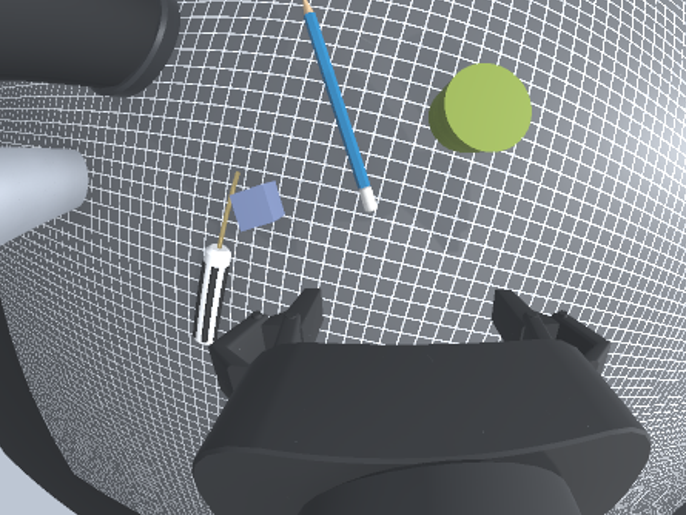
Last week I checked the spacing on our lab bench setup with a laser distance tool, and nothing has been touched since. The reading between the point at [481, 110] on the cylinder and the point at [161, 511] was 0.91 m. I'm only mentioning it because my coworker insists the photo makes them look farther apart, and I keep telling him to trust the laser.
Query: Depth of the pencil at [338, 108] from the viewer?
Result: 0.239 m
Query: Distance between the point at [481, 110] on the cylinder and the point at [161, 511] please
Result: 0.91 m
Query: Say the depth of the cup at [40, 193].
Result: 0.224 m
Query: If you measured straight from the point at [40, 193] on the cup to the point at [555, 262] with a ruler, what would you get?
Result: 0.501 m
